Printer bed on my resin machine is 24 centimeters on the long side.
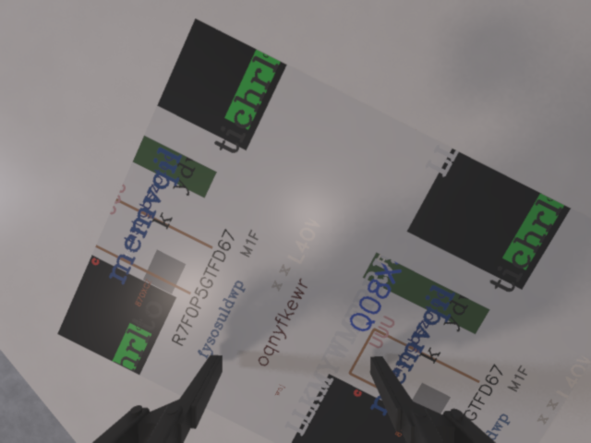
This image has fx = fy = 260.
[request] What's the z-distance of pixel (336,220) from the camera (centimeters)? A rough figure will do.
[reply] 16
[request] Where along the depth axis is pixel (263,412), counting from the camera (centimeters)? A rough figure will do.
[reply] 17
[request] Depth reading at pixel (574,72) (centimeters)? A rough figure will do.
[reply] 15
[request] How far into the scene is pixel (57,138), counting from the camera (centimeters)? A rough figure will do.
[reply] 16
